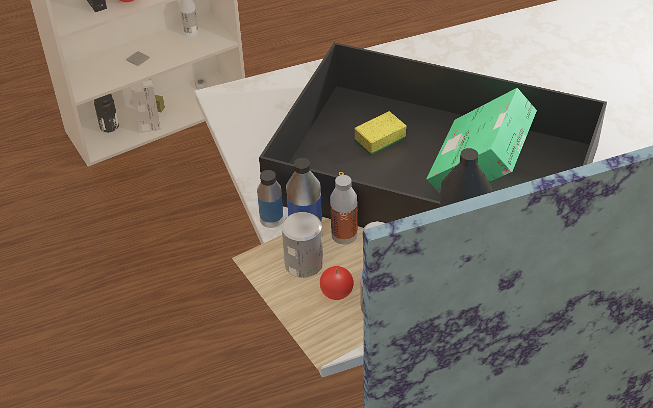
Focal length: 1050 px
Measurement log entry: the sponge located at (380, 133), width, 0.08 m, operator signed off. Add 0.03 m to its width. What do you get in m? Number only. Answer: 0.11
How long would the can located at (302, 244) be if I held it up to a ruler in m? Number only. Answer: 0.15
